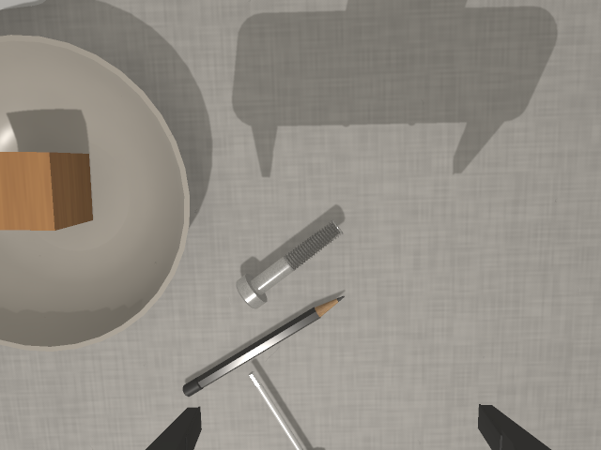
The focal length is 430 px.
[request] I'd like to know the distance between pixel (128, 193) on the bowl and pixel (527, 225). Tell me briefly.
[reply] Straight-line distance, pixel (128, 193) on the bowl to pixel (527, 225): 26.2 cm.
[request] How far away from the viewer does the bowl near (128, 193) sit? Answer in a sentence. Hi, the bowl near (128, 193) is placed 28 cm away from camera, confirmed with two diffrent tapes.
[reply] Relative to the camera, the bowl near (128, 193) sits at a depth of 28 cm.
